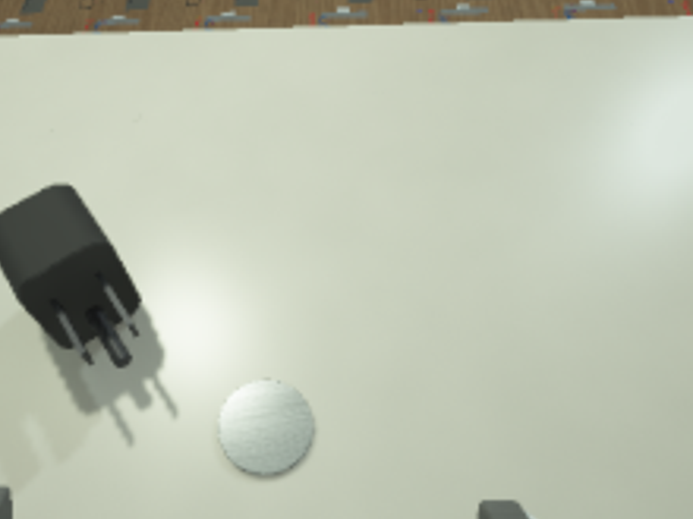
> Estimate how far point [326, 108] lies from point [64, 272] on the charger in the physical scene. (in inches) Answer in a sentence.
As the crow flies, point [64, 272] on the charger to point [326, 108] is 4.4 inches.
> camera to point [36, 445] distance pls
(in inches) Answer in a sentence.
Point [36, 445] sits 6.2 inches from the camera.
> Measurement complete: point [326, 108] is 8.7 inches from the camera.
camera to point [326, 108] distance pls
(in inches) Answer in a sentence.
In camera coordinates, point [326, 108] has a depth of 8.7 inches.
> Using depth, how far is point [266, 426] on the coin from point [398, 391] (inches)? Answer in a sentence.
As the crow flies, point [266, 426] on the coin to point [398, 391] is 1.4 inches.
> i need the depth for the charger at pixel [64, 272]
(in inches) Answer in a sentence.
The camera is separated from the charger at pixel [64, 272] by 5.7 inches.
